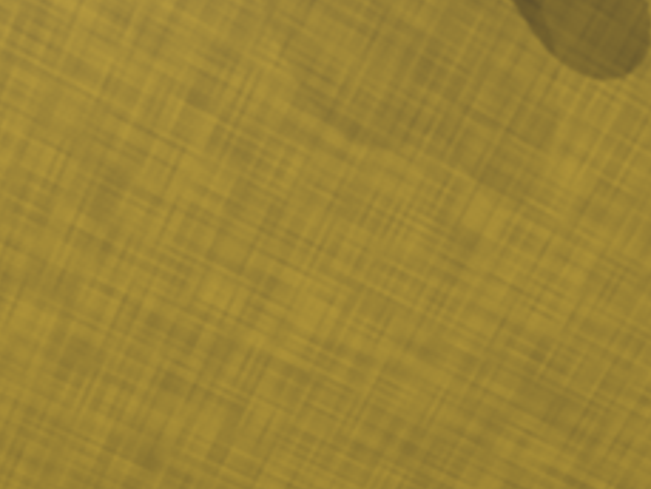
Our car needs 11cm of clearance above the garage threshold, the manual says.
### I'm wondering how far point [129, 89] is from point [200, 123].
About 1.8cm.

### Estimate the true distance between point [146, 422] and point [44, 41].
Roughly 9.4cm.

